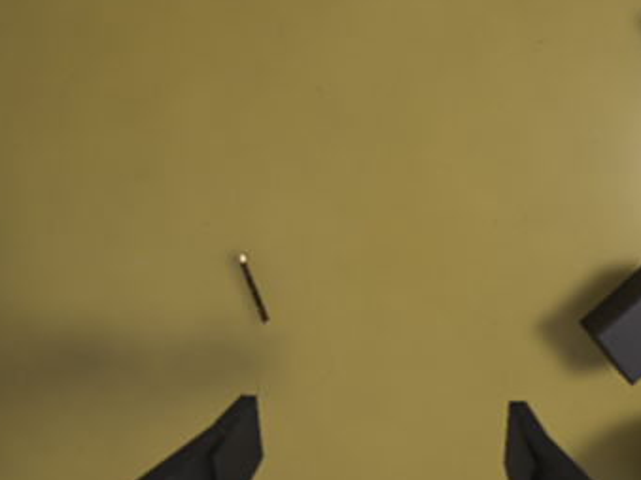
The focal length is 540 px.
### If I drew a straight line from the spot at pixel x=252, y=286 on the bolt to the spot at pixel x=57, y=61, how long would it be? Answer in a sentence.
Taking depth into account, the spot at pixel x=252, y=286 on the bolt and the spot at pixel x=57, y=61 are 15.3 centimetres apart.

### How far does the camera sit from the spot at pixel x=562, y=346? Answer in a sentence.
In camera coordinates, the spot at pixel x=562, y=346 has a depth of 22 centimetres.

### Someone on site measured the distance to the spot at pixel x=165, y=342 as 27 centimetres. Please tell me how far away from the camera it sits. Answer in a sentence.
Along the camera's viewing axis, the spot at pixel x=165, y=342 is 27 centimetres out.

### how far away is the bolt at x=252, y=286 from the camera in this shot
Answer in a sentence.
The bolt at x=252, y=286 has a depth from the camera of 25.3 centimetres.

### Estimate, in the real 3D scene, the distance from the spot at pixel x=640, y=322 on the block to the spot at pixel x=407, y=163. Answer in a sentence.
Going straight from the spot at pixel x=640, y=322 on the block to the spot at pixel x=407, y=163 covers 12.5 centimetres.

